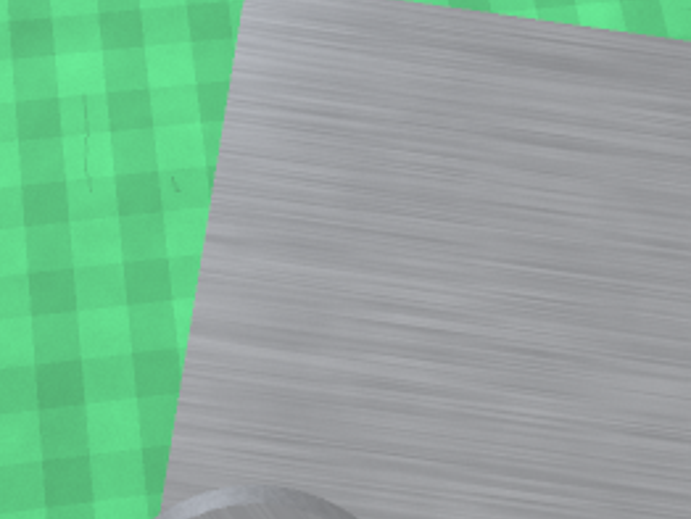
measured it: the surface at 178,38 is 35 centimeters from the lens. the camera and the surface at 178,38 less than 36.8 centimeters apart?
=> yes
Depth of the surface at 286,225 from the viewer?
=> 33.3 centimeters
